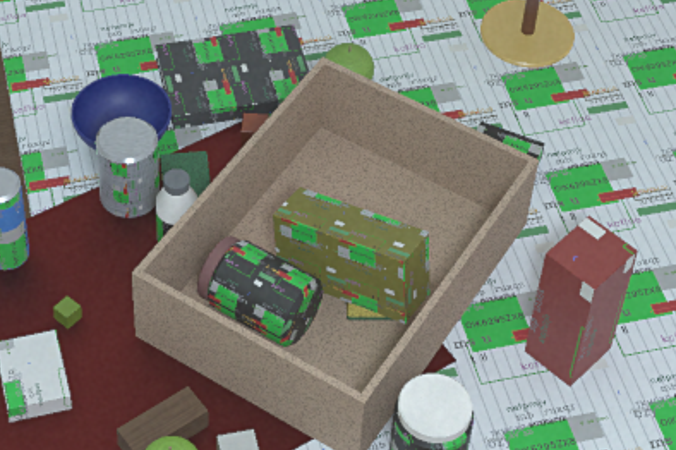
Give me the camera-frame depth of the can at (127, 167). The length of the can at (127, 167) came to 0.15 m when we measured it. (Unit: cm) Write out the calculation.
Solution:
Physical span = 15.0 cm (given)
Edges: (125, 117), (131, 216)
Apparent span = √((131 - 125)² + (216 - 117)²) = 99 px
Focal length ≈ 1730 px
Depth = focal length × physical span / apparent span = 1730 × 15.0 / 99 = 262.1 cm
